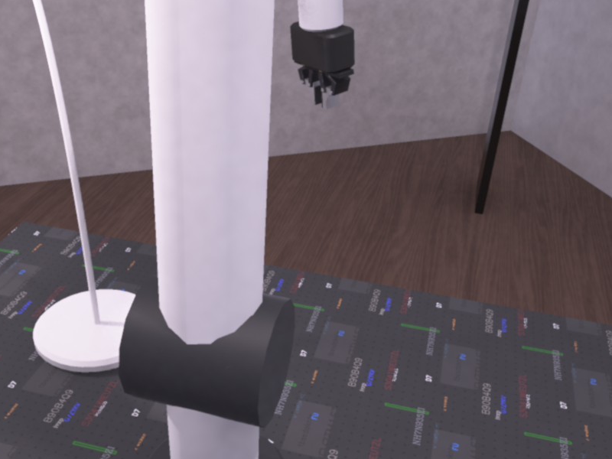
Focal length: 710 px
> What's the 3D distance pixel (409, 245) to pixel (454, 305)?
177.3 centimetres
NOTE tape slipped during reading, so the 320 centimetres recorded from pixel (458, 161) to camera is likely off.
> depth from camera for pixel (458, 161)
345.8 centimetres
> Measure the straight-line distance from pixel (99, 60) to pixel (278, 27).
77.4 centimetres
